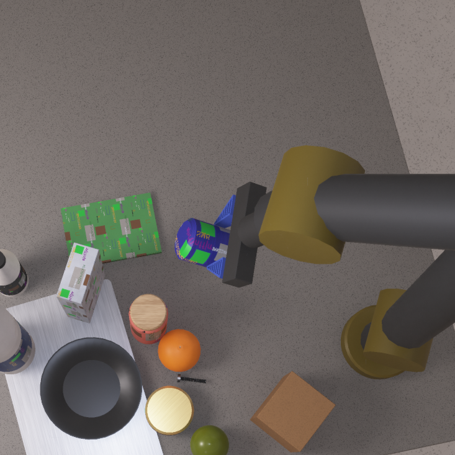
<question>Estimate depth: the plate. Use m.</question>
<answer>1.37 metres.</answer>
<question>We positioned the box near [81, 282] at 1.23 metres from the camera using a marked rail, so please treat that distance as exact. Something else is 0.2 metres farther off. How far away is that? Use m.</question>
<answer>1.43 metres.</answer>
